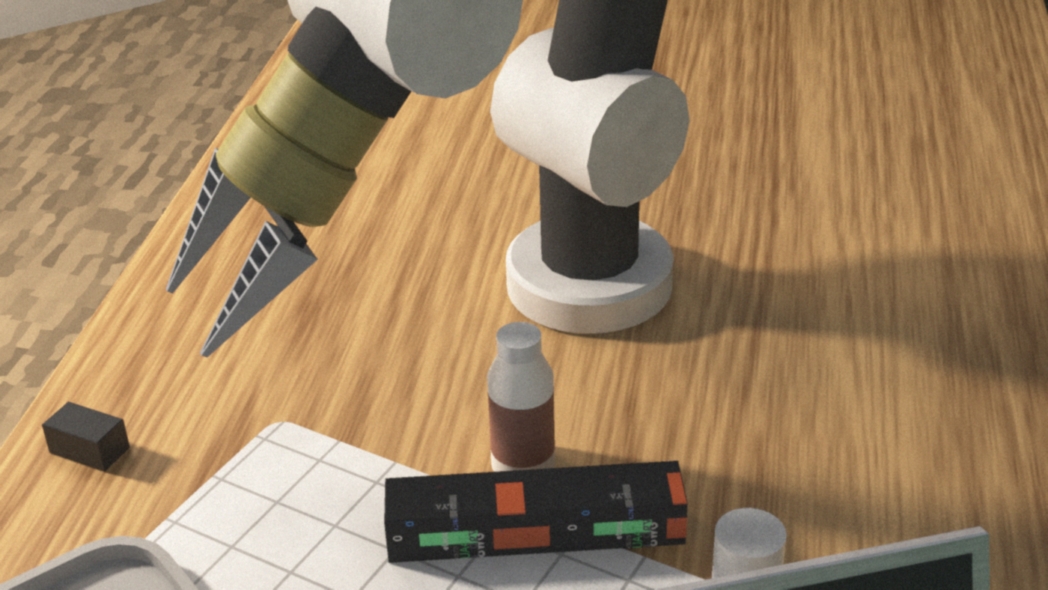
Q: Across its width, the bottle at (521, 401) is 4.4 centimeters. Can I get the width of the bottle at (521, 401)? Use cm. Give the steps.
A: Physical size = 4.4 cm (as stated)
There's nothing to calculate: the width is 4.4 cm.
